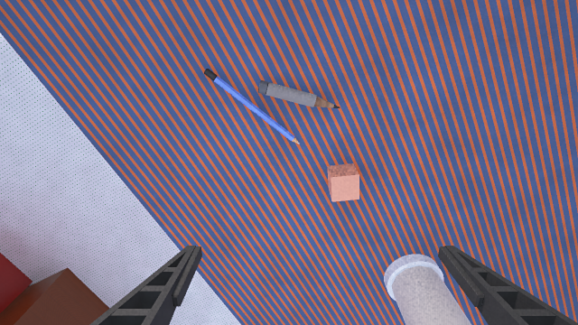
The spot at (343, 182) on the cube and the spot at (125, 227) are 114 centimetres apart.
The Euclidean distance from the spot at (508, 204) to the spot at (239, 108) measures 41.4 centimetres.
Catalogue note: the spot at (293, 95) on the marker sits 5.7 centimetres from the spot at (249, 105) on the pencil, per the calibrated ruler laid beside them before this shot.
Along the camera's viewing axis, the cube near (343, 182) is 38.6 centimetres out.
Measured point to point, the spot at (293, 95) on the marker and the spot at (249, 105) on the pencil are 5.7 centimetres apart.
